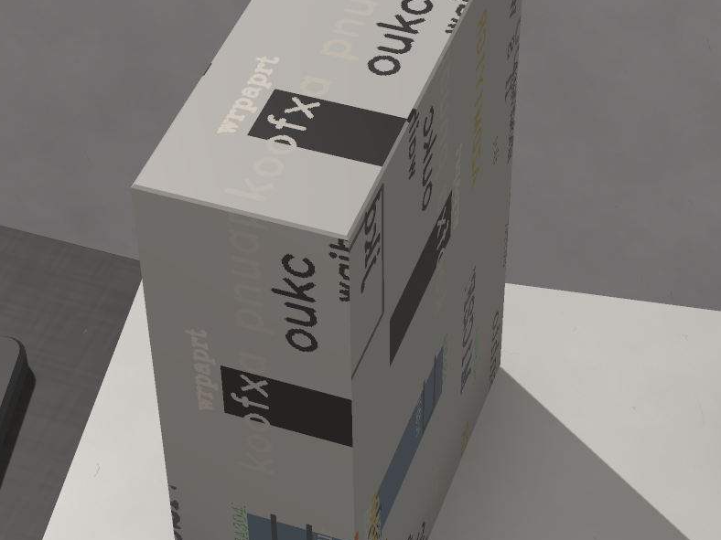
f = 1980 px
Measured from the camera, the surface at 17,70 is 126.8 centimetres away.
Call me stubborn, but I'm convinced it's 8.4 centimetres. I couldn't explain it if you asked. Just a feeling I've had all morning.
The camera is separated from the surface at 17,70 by 126.8 centimetres.
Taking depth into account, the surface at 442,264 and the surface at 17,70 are 72.1 centimetres apart.
